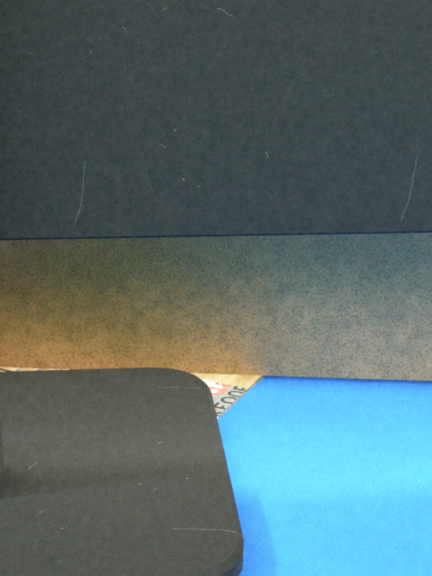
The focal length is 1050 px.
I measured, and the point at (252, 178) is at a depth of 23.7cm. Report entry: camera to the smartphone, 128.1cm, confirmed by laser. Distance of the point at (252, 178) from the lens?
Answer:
23.7cm.
